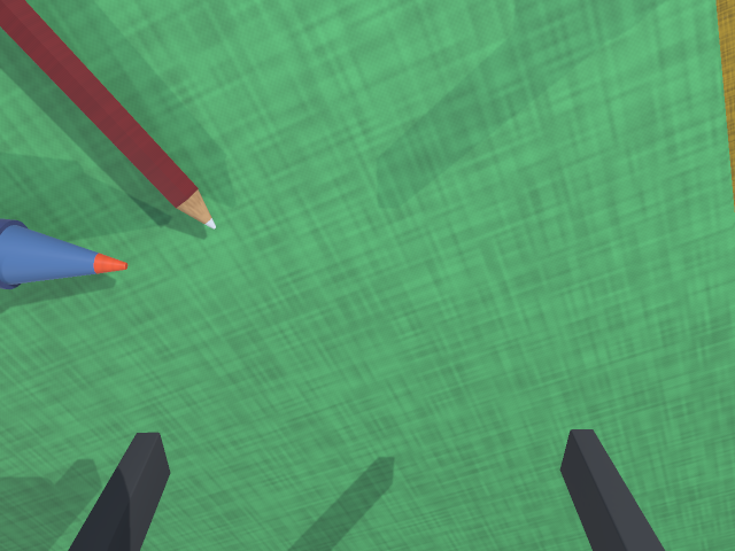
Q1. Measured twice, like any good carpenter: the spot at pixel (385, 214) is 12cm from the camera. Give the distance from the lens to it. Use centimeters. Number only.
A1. 12

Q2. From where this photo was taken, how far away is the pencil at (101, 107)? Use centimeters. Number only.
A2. 10.1

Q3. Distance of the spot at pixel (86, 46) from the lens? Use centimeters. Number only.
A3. 10.2

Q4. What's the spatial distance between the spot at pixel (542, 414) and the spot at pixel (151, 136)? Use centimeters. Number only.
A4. 12.6

